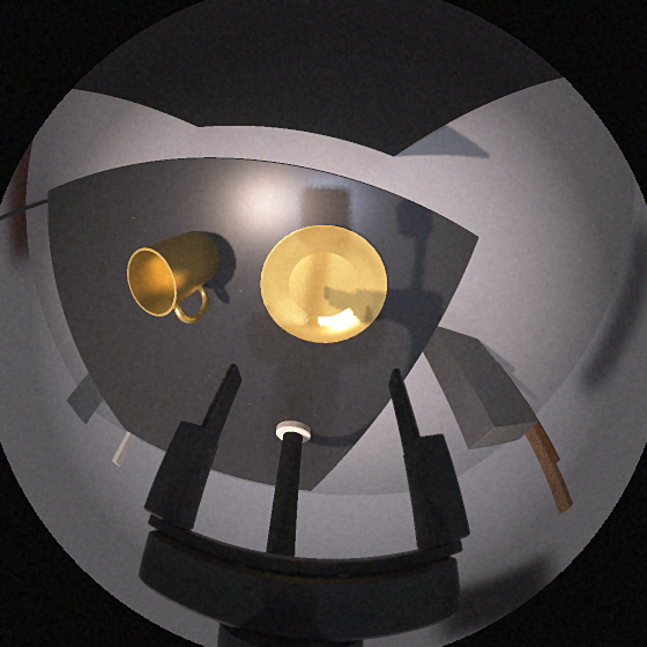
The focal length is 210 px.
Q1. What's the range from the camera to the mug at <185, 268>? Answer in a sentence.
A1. The range from the camera to the mug at <185, 268> is 0.206 m.

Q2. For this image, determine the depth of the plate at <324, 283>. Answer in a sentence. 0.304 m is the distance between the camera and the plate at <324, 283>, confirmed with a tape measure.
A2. The z-distance from the camera to the plate at <324, 283> is 0.304 m.

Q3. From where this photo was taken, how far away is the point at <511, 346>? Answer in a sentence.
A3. Seen from the camera, the point at <511, 346> lies at a depth of 1.427 m.

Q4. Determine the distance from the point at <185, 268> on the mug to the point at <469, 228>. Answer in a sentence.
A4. Between the point at <185, 268> on the mug and the point at <469, 228>, the distance is 1.384 m.

